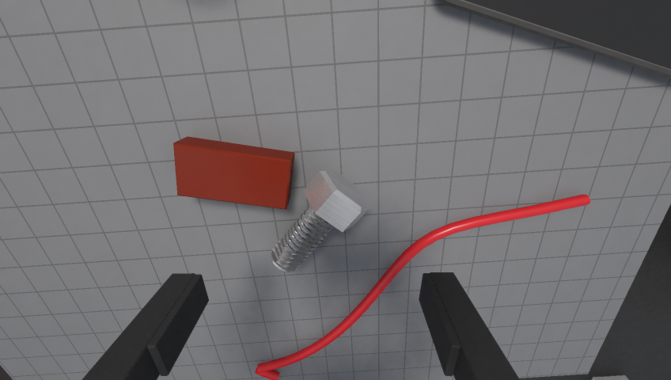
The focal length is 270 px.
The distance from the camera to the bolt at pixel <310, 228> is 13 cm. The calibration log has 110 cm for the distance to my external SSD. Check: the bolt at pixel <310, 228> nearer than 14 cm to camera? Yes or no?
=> yes
